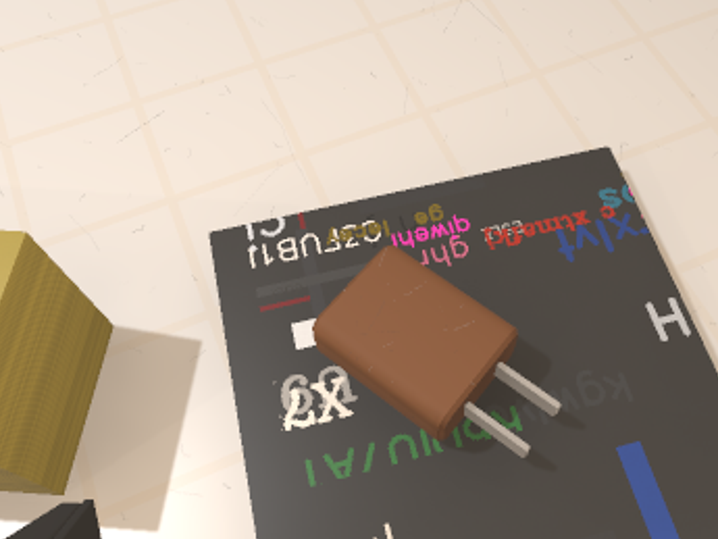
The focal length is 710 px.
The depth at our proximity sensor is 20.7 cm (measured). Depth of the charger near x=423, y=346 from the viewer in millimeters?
162 mm
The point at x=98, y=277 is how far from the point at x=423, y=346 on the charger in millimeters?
104 mm
